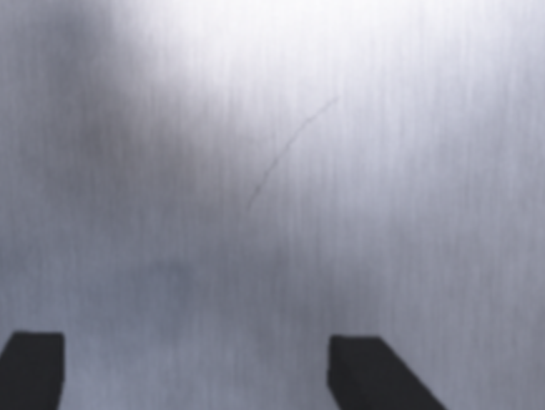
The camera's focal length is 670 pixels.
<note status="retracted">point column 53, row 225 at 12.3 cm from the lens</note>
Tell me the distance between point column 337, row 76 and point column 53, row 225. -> 8.2 cm
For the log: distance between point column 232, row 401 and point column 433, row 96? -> 9.7 cm
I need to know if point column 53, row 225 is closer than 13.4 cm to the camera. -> nope
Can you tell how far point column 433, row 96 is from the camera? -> 17.9 cm
